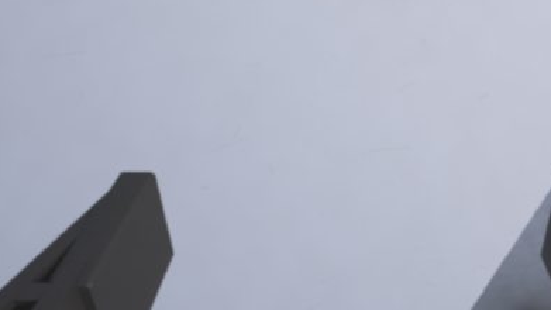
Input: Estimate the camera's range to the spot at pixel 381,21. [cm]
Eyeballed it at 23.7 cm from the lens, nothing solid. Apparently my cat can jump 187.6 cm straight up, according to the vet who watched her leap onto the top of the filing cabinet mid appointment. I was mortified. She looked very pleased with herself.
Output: Estimated at 36.9 centimeters.
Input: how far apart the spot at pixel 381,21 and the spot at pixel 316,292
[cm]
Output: Looks like 29.5 centimeters.
